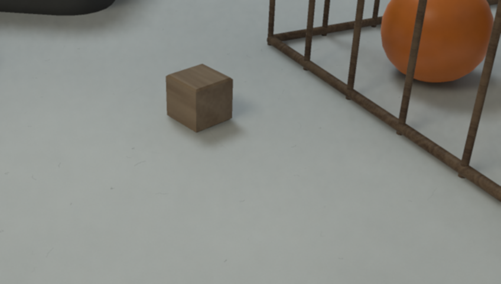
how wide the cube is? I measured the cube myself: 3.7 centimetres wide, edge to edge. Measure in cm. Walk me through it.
Physical span ≈ 3.7 cm, as given
So the width is 3.7 cm.
